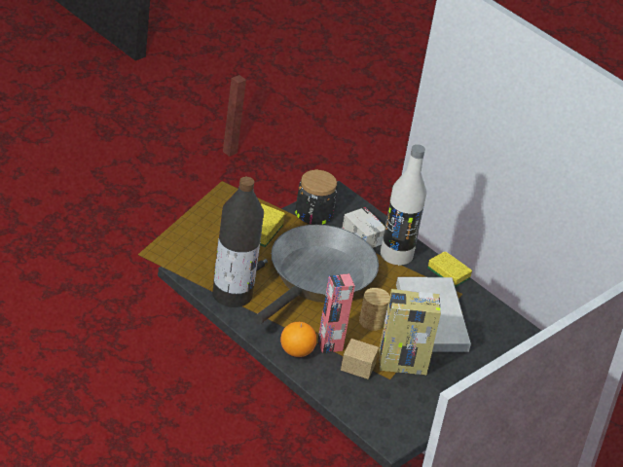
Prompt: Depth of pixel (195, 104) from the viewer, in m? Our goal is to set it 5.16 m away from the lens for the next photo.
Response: 5.8

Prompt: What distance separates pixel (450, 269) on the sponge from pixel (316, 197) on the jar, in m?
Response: 0.34

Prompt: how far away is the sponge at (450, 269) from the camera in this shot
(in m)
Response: 3.83

